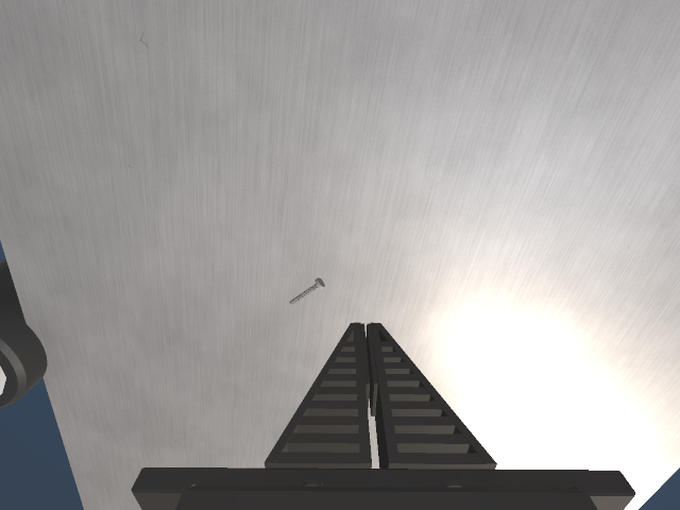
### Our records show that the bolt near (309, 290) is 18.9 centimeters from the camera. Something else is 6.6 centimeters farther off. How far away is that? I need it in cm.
That would be 25.5 centimeters.

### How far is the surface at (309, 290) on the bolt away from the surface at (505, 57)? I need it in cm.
14.8 centimeters

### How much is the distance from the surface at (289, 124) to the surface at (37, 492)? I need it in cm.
It comes to 218.8 centimeters.

